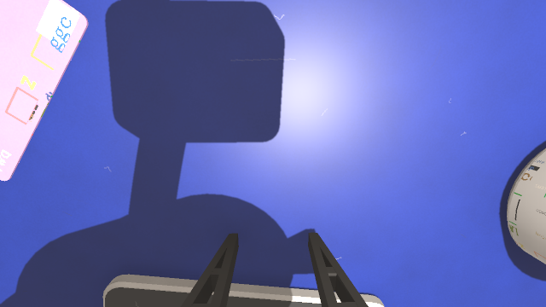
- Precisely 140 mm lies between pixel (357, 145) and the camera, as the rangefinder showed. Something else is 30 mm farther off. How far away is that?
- 170 mm
